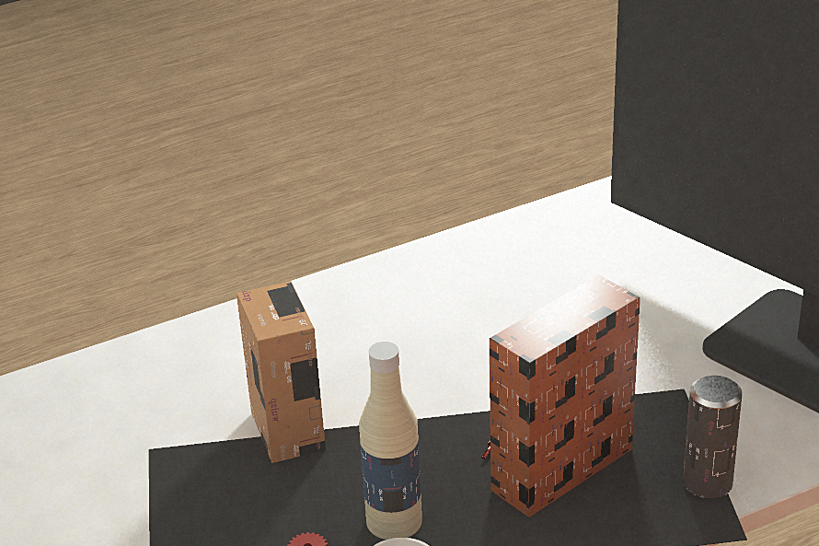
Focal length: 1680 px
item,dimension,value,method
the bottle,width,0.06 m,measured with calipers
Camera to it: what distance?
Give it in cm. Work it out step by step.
Real size = 6.0 cm (as stated)
Edges: (360, 441), (417, 438)
Apparent size = sqrt((417 - 360)**2 + (441 - 438)**2) = 57 px
Depth = focal length * real size / apparent size = 1680 * 6.0 / 57 = 176.8 cm
